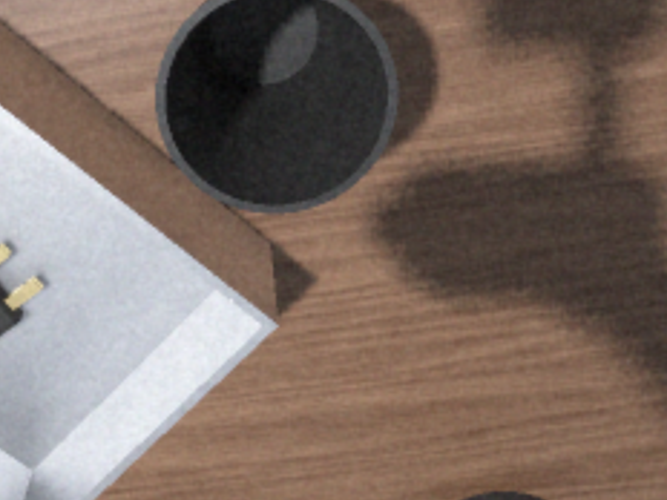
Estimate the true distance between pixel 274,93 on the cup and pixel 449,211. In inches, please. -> 4.1 inches
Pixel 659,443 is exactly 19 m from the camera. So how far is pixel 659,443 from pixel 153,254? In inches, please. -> 11.2 inches
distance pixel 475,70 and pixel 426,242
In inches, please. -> 3.3 inches
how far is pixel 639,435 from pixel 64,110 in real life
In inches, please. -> 13.3 inches
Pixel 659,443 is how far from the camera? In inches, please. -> About 18.6 inches, going by the photo. Is 19 m a typo?
